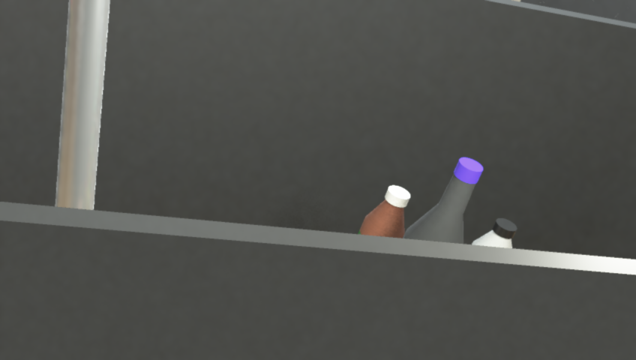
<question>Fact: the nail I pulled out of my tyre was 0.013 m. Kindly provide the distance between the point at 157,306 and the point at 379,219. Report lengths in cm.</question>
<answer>around 97 cm</answer>
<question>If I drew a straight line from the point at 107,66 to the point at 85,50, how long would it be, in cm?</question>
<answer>around 53.4 cm</answer>
